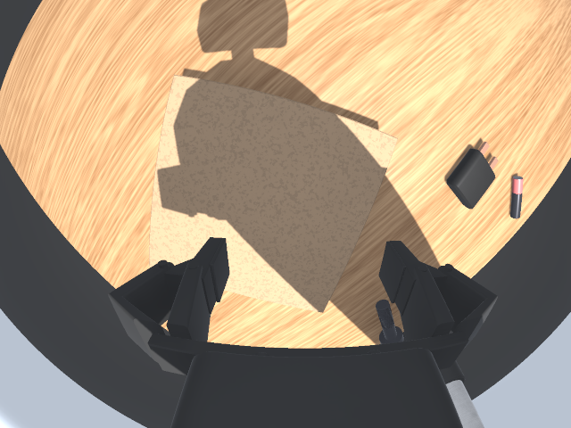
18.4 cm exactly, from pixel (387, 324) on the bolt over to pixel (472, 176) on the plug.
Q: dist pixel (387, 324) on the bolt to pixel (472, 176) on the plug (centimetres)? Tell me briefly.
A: That's given as 18.4 cm.
